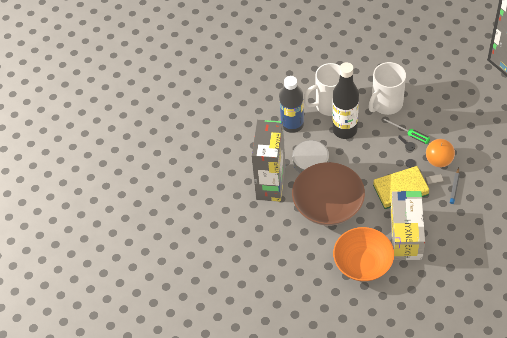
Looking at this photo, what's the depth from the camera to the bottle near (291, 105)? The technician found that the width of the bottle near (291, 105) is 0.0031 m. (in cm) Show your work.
0.0031 m can't be right, so I'll go by the picture.
Physical size ~ 5.6 cm
Edge pixels: (279, 104), (303, 103)
Size in pixels = sqrt((303 - 279)**2 + (104 - 103)**2) = 24 px
Focal length ~ 1030 px
Distance from the camera = focal length * physical size / size in pixels = 1030 * 5.6 / 24 = 240.3 cm
